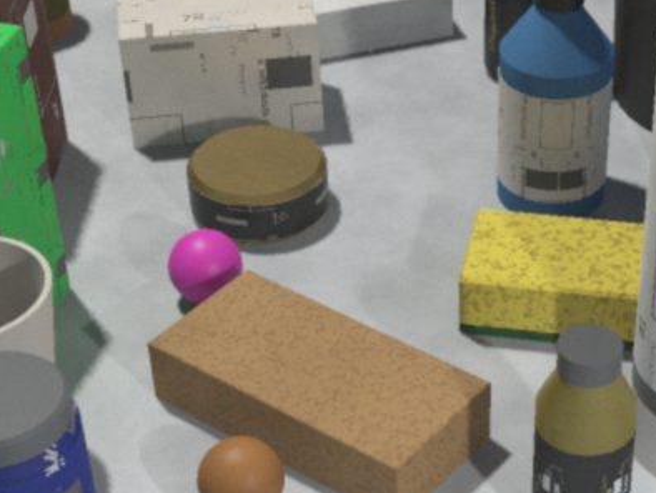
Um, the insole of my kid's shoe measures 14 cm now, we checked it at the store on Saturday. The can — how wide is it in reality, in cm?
8
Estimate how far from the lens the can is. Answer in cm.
101
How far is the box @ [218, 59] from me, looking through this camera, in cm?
107
